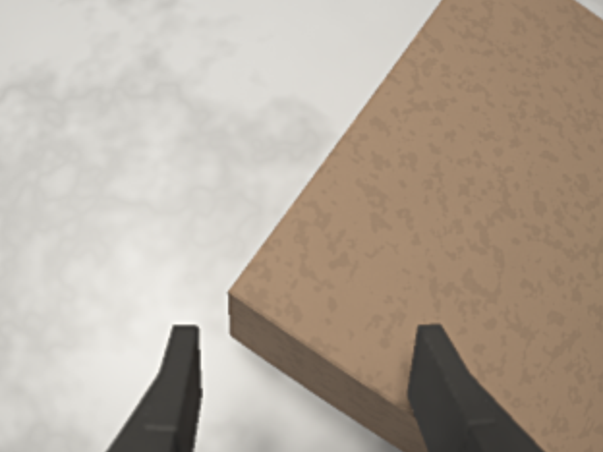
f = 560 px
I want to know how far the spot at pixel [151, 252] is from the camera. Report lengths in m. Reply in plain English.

0.207 m or so.

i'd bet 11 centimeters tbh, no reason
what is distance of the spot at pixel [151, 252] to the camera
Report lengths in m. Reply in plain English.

I'd estimate 0.207 m.

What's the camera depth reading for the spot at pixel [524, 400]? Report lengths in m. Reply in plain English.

Estimated at 0.129 m.

